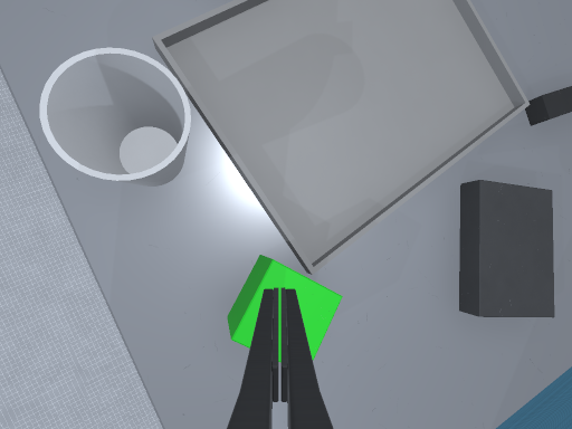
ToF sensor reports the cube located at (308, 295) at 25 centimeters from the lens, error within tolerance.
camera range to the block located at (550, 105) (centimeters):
40.2
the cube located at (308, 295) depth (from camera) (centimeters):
25
